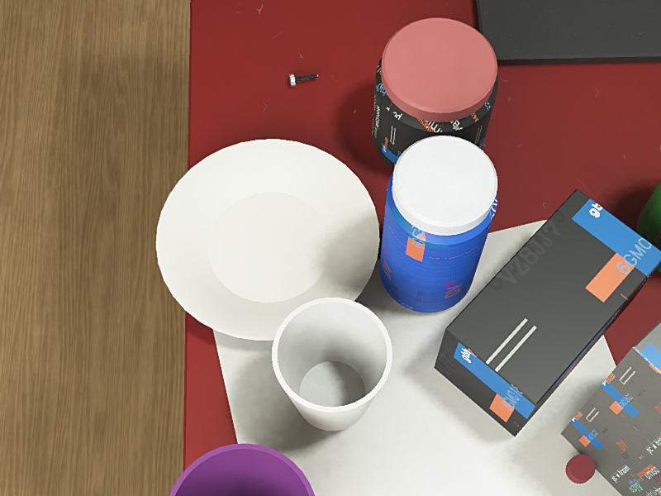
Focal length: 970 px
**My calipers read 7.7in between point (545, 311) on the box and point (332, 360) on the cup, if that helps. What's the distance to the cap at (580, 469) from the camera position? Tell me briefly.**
The depth is 31.7in.

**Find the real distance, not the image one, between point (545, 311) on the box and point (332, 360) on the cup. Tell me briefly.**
According to the information above, 7.7in.

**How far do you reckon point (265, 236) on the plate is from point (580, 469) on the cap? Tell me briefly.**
I get 13.7in.

